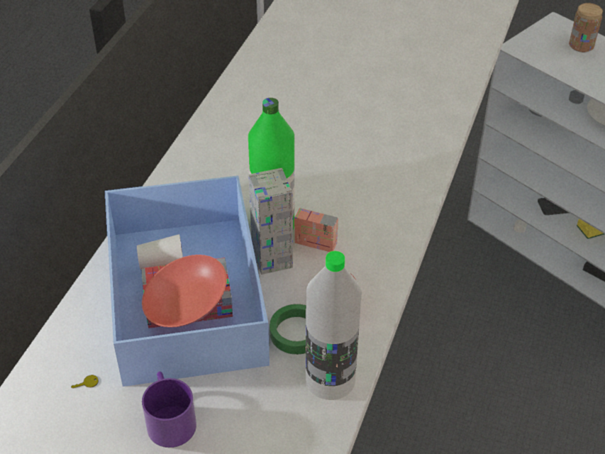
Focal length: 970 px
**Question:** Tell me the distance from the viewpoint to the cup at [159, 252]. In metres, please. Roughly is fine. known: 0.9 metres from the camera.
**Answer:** 0.9

